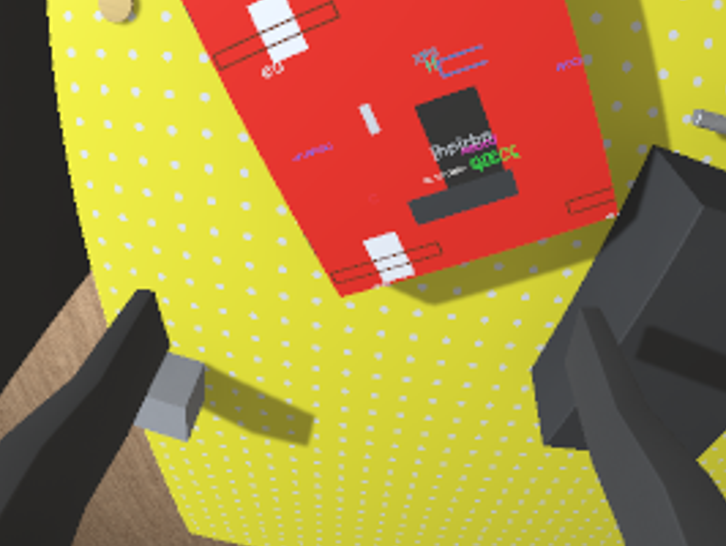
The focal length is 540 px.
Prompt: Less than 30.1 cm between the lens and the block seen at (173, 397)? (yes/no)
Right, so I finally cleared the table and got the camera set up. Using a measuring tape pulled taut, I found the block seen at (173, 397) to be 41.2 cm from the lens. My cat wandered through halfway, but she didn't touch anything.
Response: No

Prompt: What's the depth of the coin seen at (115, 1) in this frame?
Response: 26.7 cm

